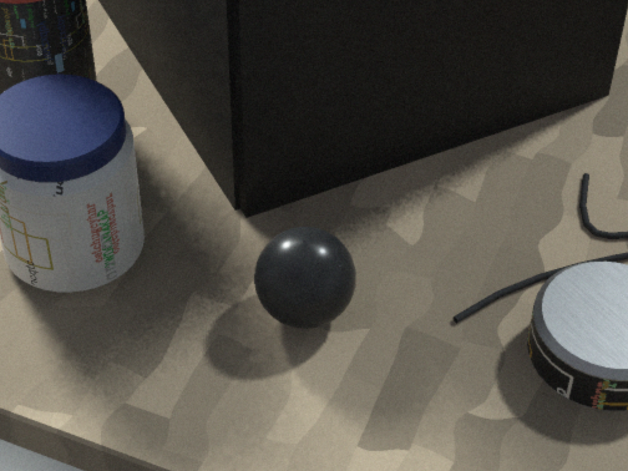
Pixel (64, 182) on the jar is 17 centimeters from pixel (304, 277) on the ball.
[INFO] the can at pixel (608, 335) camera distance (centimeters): 89.3
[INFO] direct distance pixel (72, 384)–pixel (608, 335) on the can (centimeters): 35.8
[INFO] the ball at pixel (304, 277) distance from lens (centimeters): 90.2
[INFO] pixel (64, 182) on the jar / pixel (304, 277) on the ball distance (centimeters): 17
